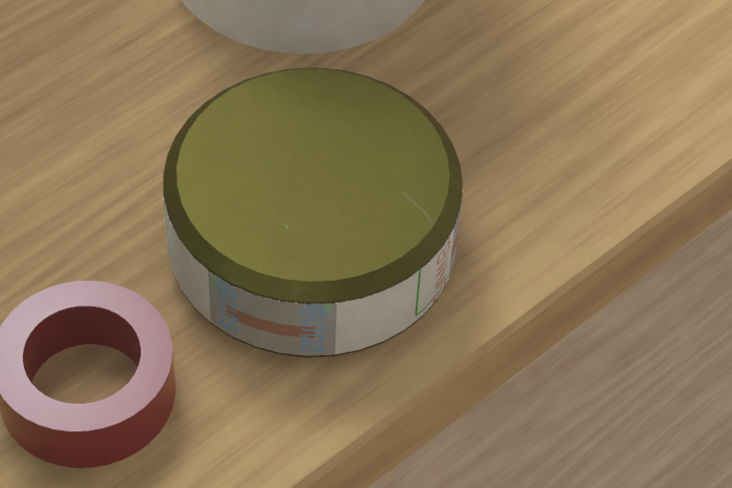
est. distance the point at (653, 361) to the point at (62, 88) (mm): 890
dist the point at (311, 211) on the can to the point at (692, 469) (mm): 893
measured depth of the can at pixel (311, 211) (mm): 555
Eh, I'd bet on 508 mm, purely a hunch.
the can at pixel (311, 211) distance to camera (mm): 555
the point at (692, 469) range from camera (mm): 1398
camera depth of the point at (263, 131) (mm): 572
